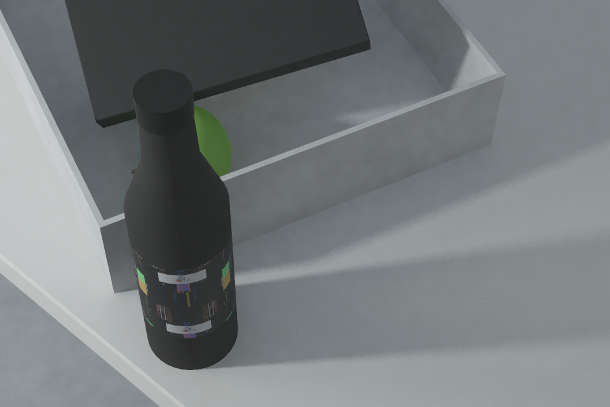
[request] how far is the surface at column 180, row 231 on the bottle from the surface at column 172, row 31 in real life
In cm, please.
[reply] 21.9 cm
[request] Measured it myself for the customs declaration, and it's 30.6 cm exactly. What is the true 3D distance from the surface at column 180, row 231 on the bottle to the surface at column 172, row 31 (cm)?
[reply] 30.6 cm
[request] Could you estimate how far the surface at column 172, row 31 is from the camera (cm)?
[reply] 112.3 cm
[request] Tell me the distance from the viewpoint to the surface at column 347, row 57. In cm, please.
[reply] 128 cm
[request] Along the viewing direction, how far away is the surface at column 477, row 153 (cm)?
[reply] 120.4 cm
